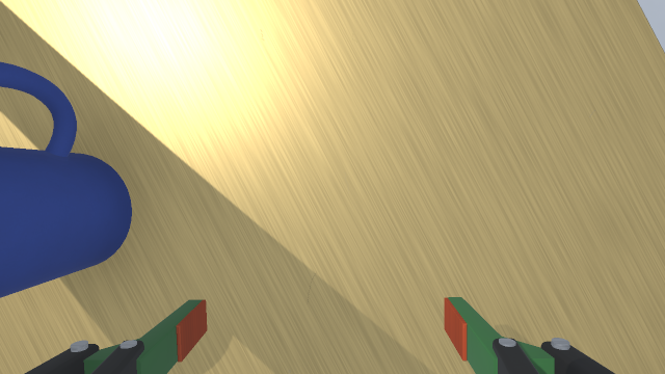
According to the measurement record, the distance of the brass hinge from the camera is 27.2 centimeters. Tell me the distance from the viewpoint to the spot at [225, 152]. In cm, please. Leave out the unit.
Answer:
22.4
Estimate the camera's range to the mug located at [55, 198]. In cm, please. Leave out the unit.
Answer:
17.1
